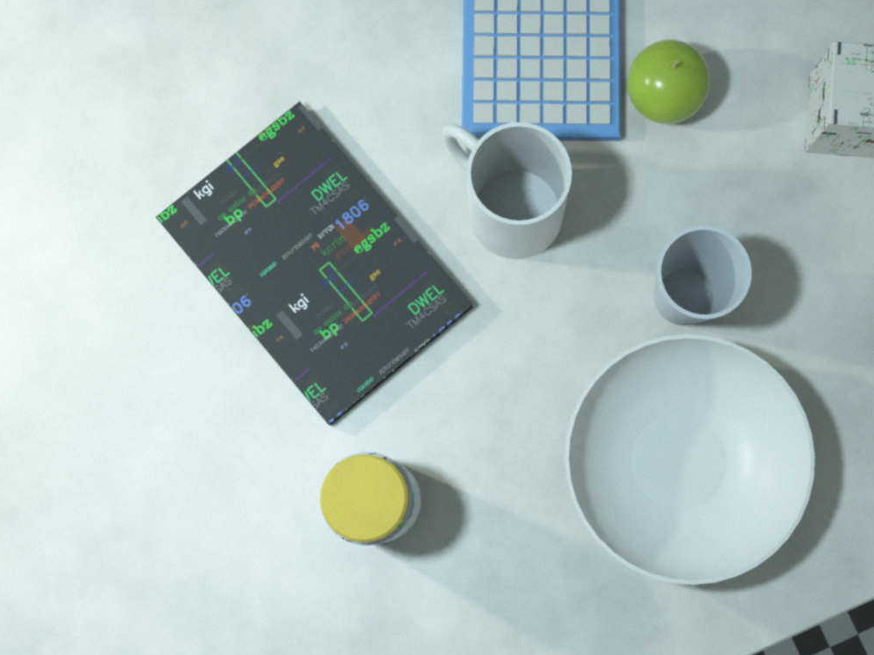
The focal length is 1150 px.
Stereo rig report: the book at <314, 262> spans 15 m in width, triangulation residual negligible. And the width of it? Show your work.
15 m can't be right, so I'll go by the picture.
Distance ≈ 92.4 cm
Opposite edges: (242, 322), (385, 202)
Span in the image = √((385 - 242)² + (322 - 202)²) = 187 px
Real span = distance · span in the image / focal length = 92.4 · 187 / 1150 = 15.0 cm
